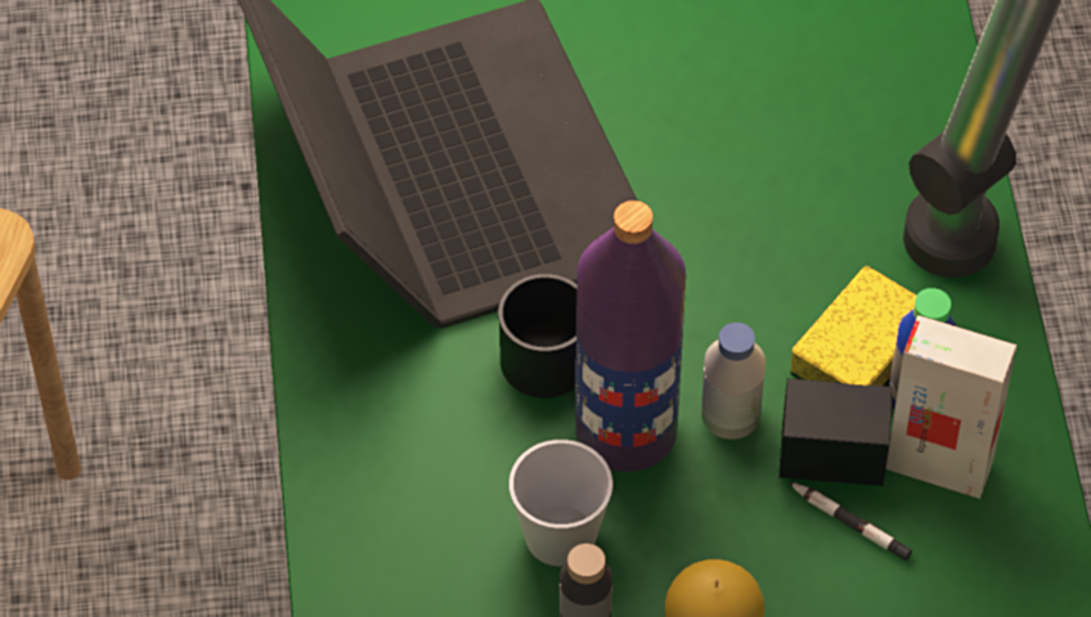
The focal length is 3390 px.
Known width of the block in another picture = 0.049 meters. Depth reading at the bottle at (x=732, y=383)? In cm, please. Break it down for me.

Physical span: about 5.0 cm
Opposite edges: (704, 378), (763, 382)
Span in pixels = sqrt((763 - 704)^2 + (382 - 378)^2) = 59 px
Depth = focal length * physical span / span in pixels = 3390 * 5.0 / 59 = 287.3 cm
